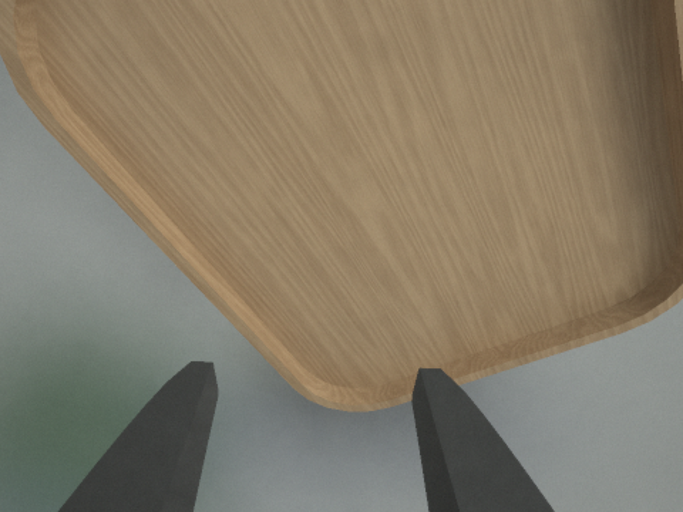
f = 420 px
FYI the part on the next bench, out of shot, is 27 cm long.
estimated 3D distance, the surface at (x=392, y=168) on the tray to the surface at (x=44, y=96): 14.9 cm
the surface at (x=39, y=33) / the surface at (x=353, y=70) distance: 12.6 cm
